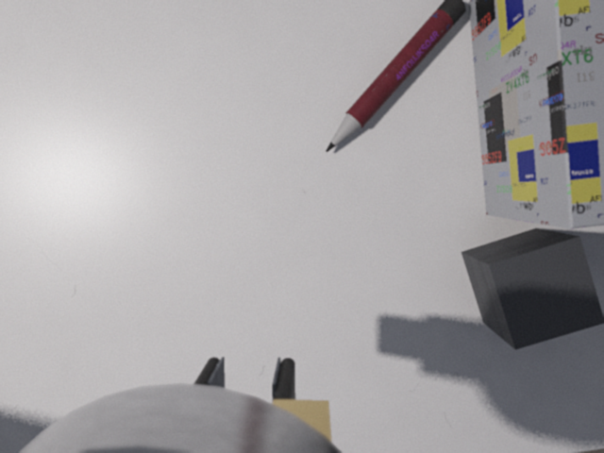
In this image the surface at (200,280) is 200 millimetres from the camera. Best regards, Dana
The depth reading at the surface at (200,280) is 200 millimetres.
